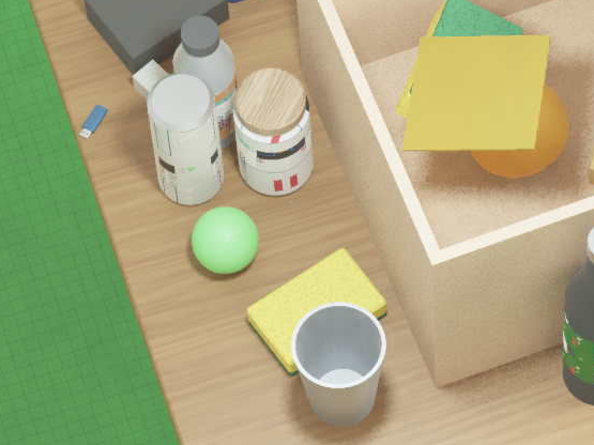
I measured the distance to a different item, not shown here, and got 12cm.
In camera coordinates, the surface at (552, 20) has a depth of 347cm.
